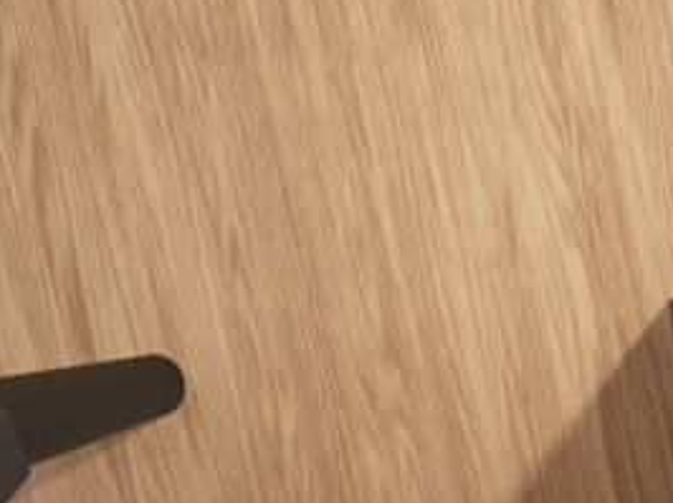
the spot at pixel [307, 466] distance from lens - 91.2 cm
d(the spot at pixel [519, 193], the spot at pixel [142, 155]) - 51.8 cm
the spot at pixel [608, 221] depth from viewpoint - 87 cm
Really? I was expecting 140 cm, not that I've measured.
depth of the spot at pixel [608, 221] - 87 cm
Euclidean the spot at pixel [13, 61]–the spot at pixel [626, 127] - 83.7 cm
